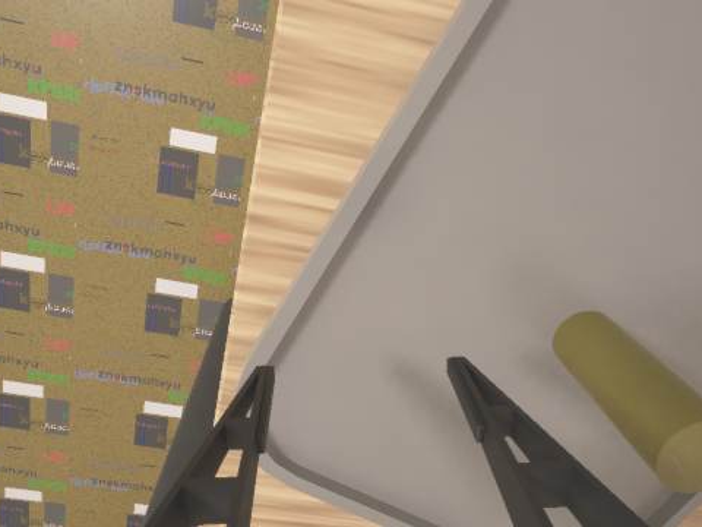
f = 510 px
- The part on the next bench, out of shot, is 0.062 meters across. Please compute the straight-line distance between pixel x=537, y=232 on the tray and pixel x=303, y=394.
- 0.133 meters
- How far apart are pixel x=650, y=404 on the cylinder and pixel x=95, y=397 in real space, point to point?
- 1.163 meters
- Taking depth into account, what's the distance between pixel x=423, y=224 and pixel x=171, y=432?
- 1.104 meters
